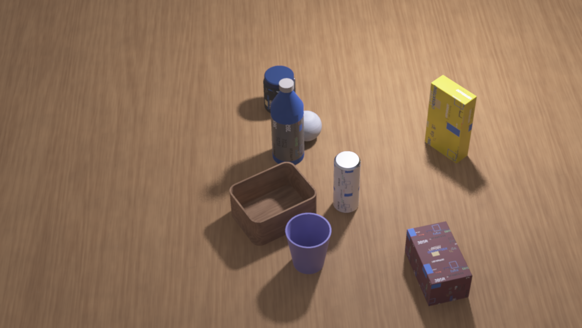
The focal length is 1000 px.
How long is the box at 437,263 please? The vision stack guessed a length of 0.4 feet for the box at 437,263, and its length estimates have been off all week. Probably 0.5 feet.
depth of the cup Roughly 6.4 feet.
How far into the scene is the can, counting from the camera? 6.5 feet.
